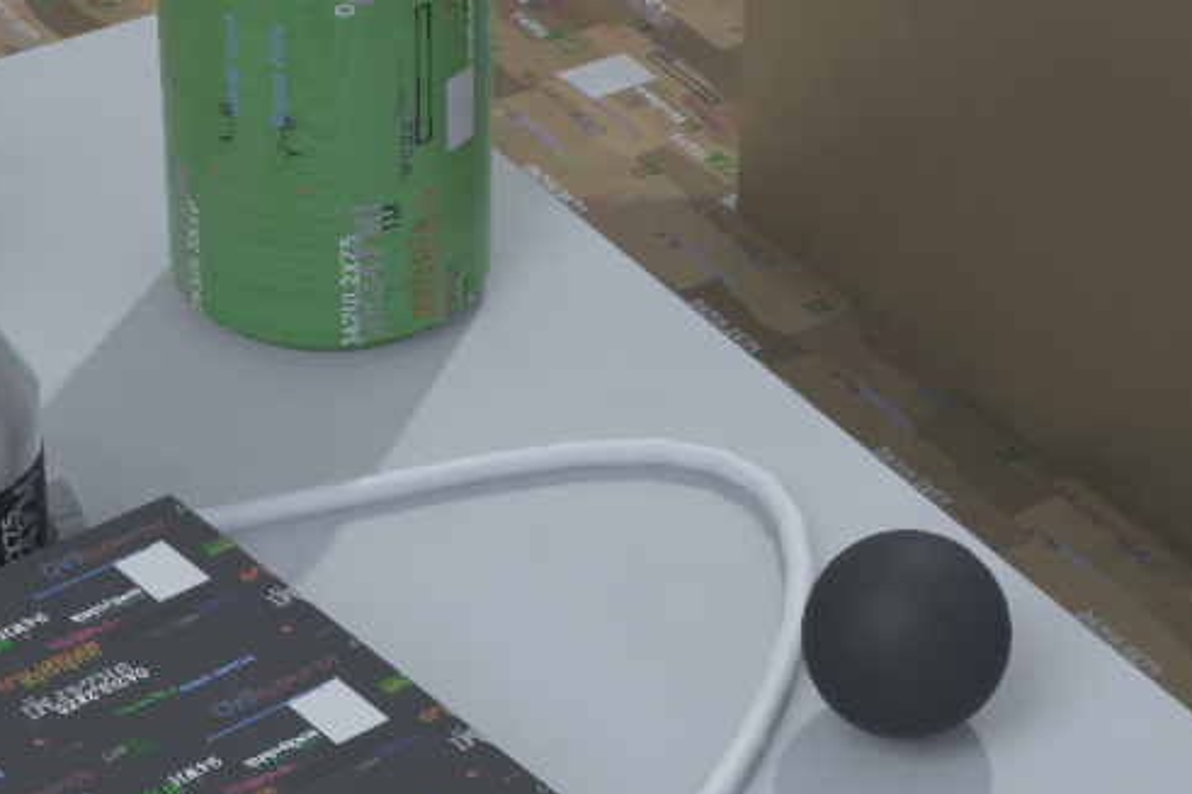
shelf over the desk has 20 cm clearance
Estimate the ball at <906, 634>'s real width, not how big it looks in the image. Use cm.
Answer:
4.6
